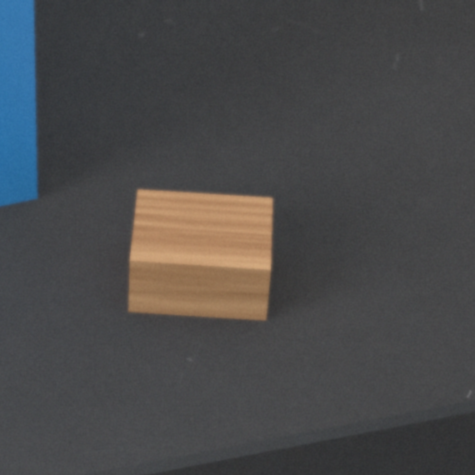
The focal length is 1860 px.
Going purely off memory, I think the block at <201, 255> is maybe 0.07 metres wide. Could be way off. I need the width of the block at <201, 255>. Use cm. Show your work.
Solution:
Depth ≈ 46.4 cm
Endpoints: (131, 250), (270, 259)
Span in pixels = √((270 − 131)² + (259 − 250)²) = 139 px
Real span = depth × span in pixels / focal length = 46.4 × 139 / 1860 = 3.5 cm
